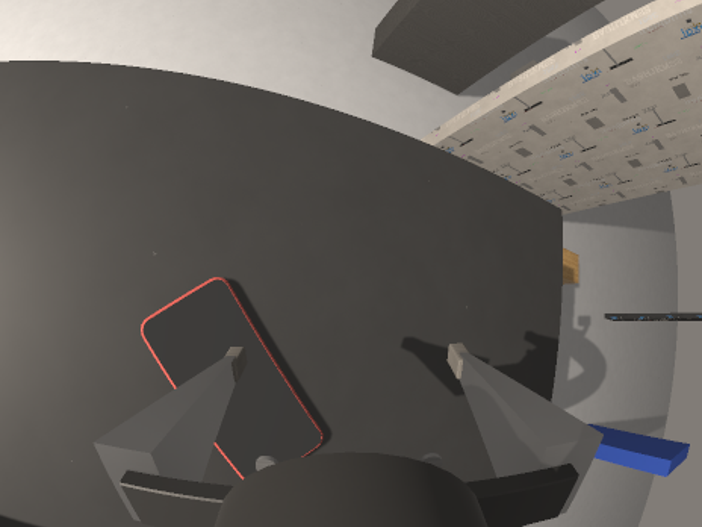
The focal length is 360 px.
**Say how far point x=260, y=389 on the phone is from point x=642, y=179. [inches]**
60.3 inches

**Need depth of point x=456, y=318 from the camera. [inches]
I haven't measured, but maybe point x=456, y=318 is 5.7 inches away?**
13.5 inches

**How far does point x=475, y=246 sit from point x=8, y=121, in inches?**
18.8 inches

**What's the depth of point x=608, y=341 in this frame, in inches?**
77.9 inches

